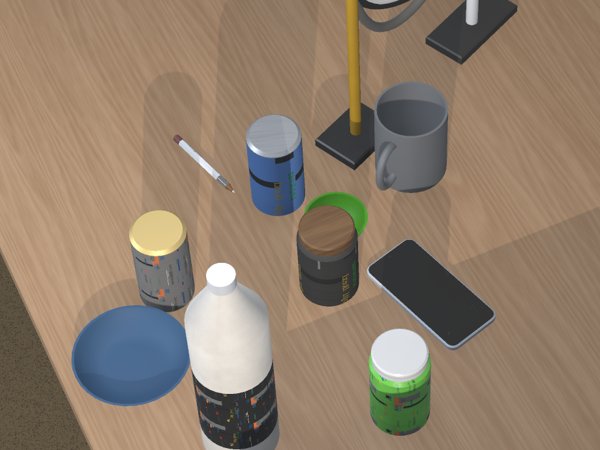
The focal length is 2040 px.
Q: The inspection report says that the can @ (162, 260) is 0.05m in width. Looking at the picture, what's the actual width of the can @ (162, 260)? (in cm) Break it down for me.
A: True span = 5.0 cm (given)
So the width is 5.0 cm.
